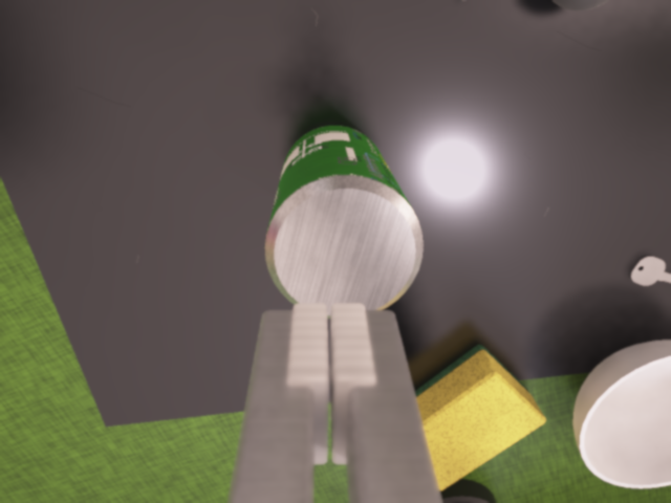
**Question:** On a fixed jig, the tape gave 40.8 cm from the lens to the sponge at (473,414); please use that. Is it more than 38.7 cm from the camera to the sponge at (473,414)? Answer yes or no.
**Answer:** Yes.

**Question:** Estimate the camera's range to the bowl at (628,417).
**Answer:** Roughly 46.6 cm.

